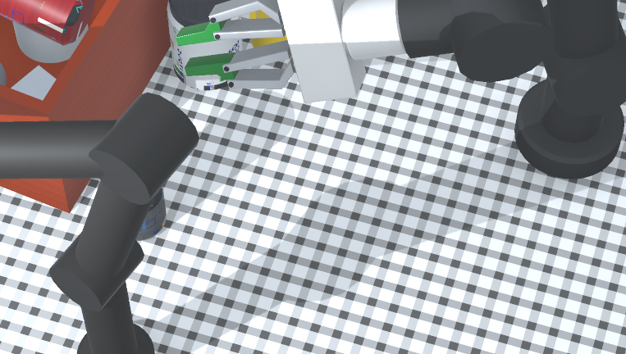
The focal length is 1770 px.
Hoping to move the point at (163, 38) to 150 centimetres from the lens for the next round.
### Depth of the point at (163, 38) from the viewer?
I'd estimate 177.5 centimetres.

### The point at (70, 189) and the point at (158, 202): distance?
It comes to 9.3 centimetres.

